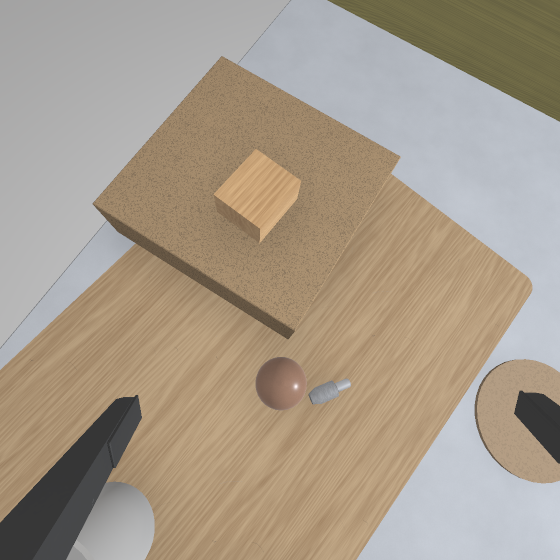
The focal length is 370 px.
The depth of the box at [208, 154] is 12.4 in.
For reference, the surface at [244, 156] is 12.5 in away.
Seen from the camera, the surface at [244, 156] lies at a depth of 12.5 in.
